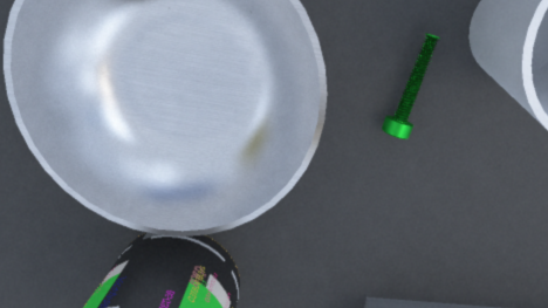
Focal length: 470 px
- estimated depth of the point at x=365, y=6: 23 cm
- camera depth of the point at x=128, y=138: 25.1 cm
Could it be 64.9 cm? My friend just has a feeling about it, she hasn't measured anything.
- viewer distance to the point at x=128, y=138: 25.1 cm
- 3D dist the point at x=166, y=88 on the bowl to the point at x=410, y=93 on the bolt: 12.4 cm
